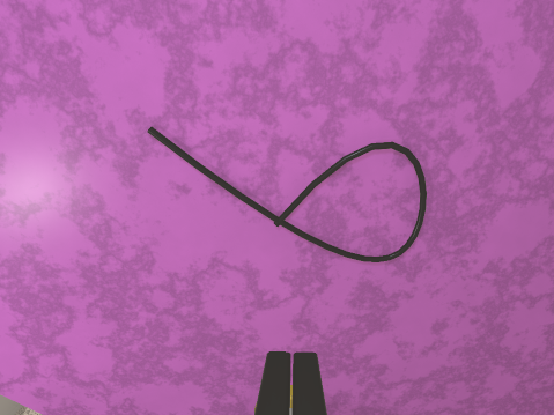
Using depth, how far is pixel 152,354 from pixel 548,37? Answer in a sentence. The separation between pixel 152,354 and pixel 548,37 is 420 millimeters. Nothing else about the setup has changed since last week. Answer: You said it's 420 millimeters.
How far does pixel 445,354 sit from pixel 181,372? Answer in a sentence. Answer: I get 269 millimeters.
